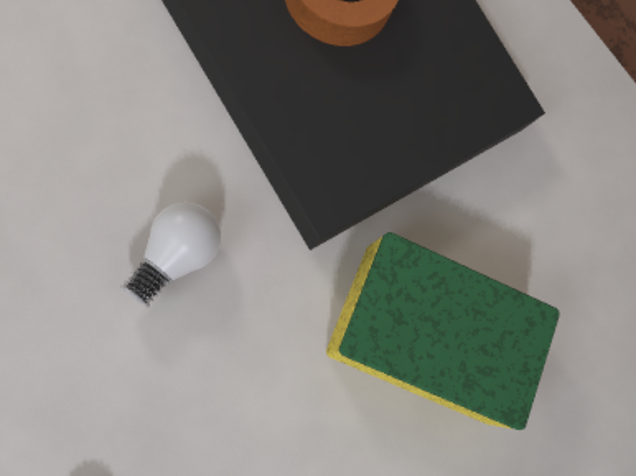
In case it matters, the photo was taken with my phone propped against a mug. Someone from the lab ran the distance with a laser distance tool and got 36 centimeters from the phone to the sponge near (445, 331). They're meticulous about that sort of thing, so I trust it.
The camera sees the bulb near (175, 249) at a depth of 35 centimeters.
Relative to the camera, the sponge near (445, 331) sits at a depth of 36 centimeters.
